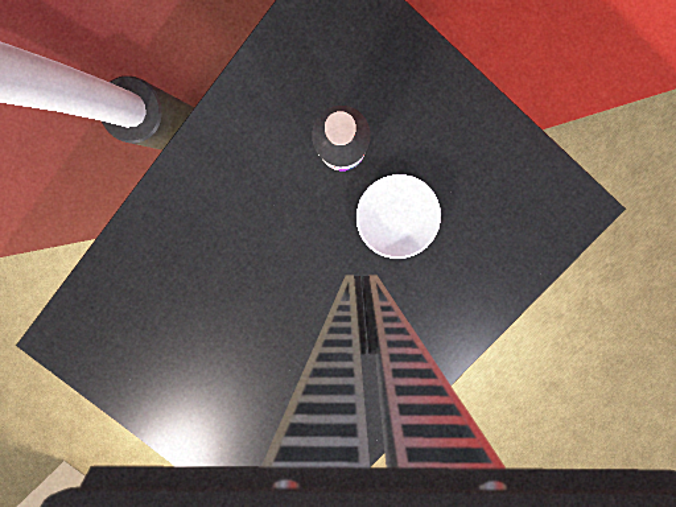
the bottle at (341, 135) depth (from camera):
37 centimetres
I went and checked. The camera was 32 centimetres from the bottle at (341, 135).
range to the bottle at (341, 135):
32 centimetres
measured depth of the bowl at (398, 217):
49 centimetres
